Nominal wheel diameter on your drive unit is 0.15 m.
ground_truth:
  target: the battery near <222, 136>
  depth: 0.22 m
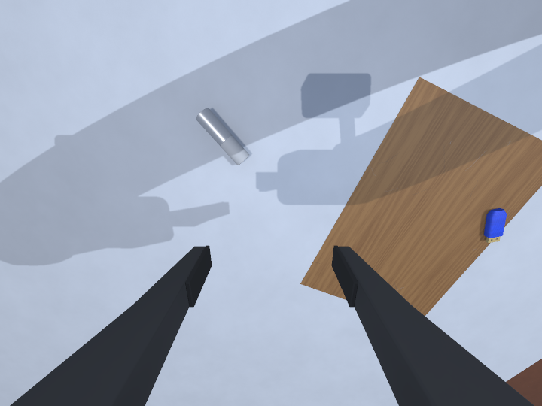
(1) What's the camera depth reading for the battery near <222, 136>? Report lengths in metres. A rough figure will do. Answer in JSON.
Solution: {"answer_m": 0.22}
